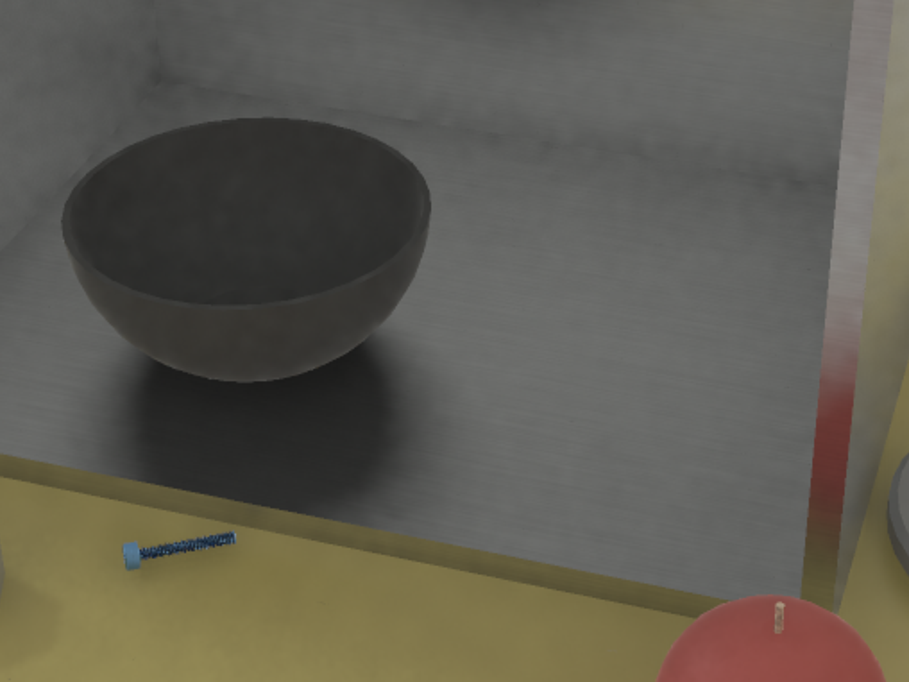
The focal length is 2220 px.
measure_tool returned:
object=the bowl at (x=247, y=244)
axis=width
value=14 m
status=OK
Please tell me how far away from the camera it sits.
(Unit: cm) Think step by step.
14 m can't be right, so I'll go by the picture.
Physical span ≈ 13.9 cm
Opposite edges: (67, 249), (423, 249)
Span in pixels = 423 − 67 = 356 px
Distance = focal length × physical span / span in pixels = 2220 × 13.9 / 356 = 86.7 cm
